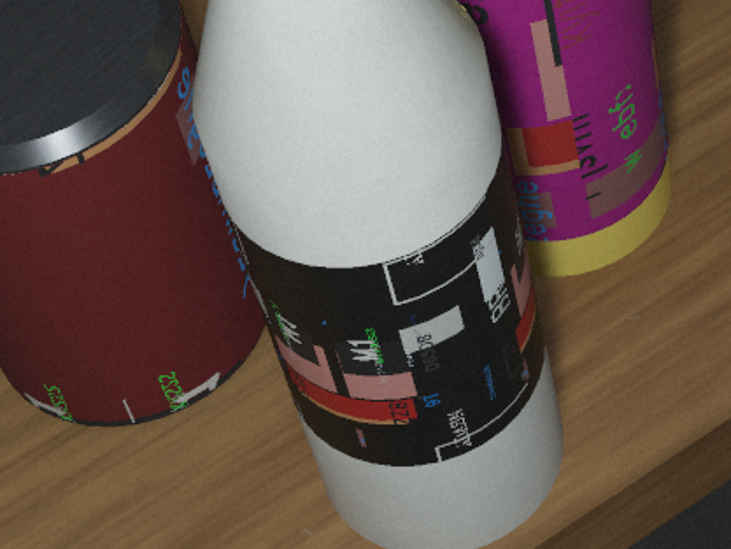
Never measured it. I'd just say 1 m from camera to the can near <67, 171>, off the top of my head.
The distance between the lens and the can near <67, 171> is 0.536 m.
